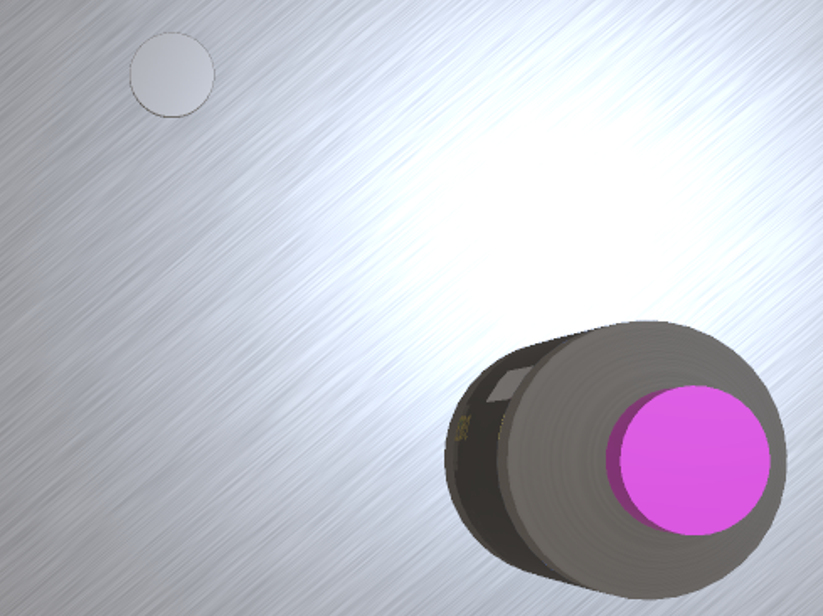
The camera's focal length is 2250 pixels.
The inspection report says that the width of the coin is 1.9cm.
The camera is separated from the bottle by 40.5cm.
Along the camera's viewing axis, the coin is 51.9cm out.
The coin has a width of 1.9cm.
